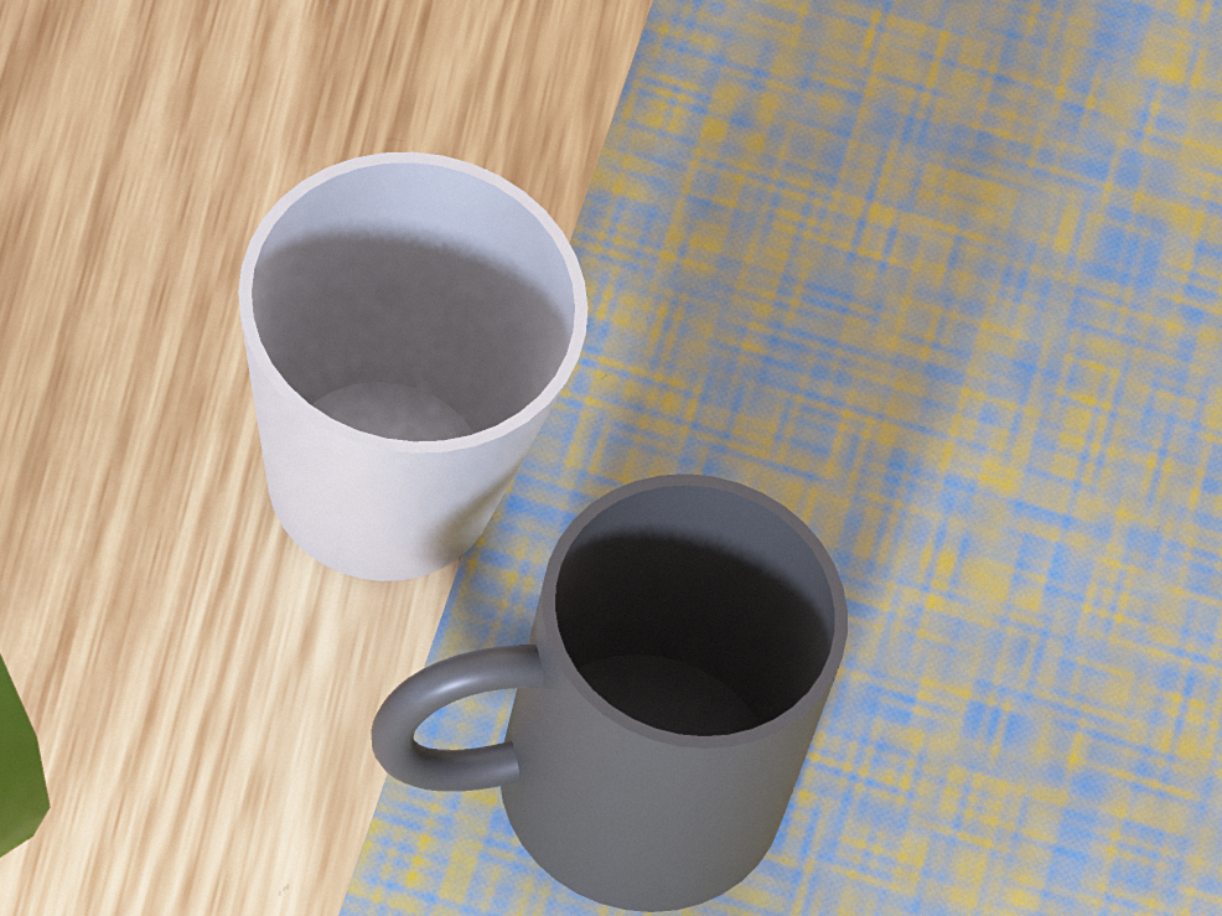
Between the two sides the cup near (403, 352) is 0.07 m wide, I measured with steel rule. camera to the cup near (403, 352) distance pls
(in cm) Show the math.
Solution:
Actual span = 7.0 cm (your figure)
Opposite edges: (241, 275), (533, 438)
Apparent span = √((533 − 241)² + (438 − 275)²) = 334 px
Focal length ≈ 4900 px
Distance from the camera = focal length × actual span / apparent span = 4900 × 7.0 / 334 = 102.7 cm
